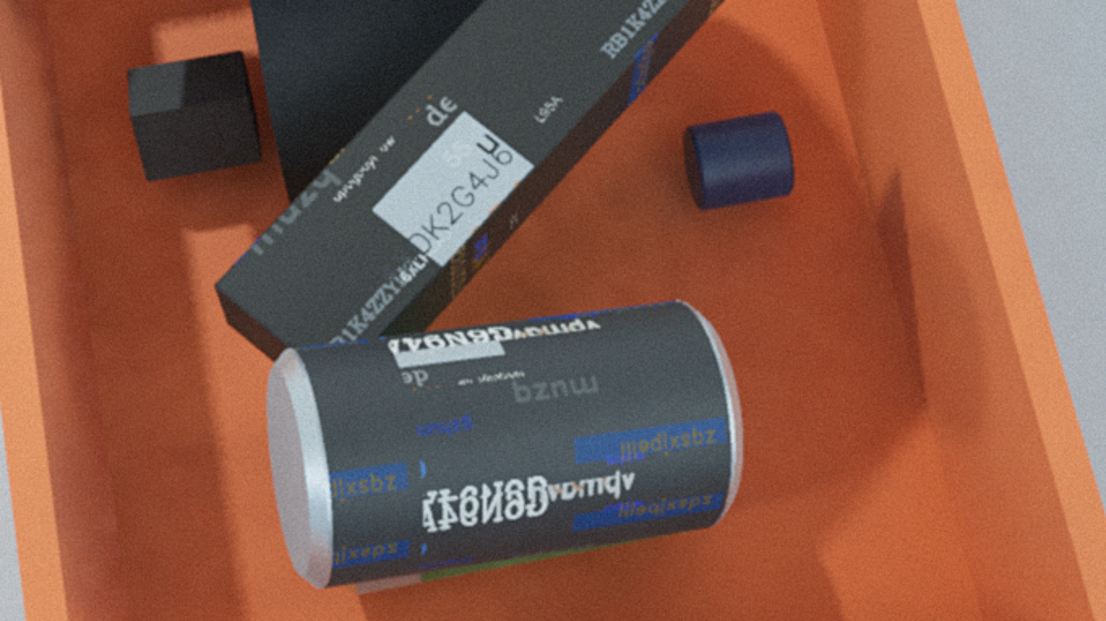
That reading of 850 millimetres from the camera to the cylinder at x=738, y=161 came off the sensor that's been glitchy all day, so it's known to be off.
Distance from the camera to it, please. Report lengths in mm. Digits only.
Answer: 720
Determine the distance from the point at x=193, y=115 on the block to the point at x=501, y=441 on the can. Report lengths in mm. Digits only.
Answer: 218
